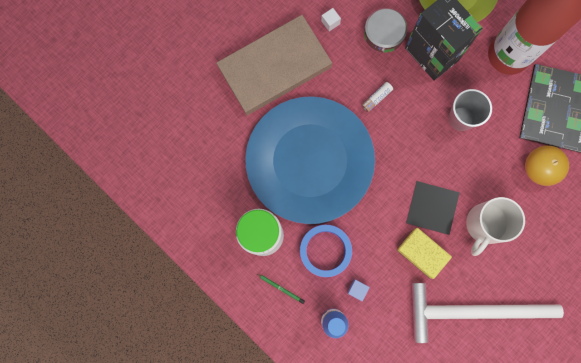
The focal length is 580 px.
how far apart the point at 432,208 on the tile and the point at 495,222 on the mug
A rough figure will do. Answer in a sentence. The distance is about 12 cm.
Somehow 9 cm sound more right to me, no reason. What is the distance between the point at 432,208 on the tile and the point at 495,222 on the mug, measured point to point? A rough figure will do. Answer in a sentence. I'd say 12 cm.
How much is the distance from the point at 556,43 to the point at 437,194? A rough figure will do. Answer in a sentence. It comes to 41 cm.
